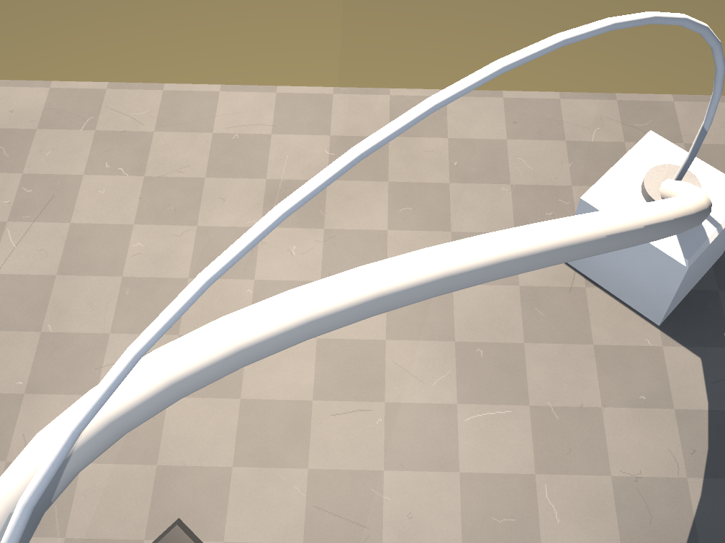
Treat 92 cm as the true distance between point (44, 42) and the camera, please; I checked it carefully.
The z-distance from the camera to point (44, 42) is 92 cm.
